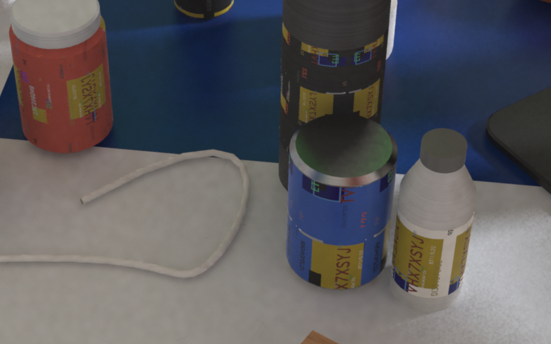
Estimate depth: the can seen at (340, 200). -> 92.5 centimeters
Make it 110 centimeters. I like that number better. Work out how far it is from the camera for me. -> 92.5 centimeters
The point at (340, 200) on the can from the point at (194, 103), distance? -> 25.4 centimeters
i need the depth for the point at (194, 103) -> 114.1 centimeters
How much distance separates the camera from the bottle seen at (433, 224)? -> 91.8 centimeters
